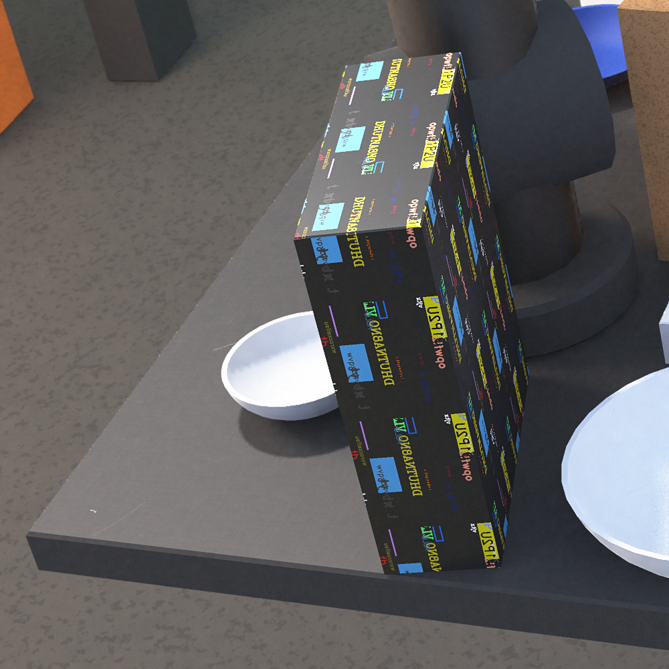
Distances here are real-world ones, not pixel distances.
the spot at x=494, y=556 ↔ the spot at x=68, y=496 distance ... 10.6 inches
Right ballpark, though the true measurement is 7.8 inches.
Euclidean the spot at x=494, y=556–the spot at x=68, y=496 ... 7.8 inches
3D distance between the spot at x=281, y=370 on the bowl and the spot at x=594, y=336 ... 5.3 inches
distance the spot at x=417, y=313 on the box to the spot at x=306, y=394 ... 7.3 inches
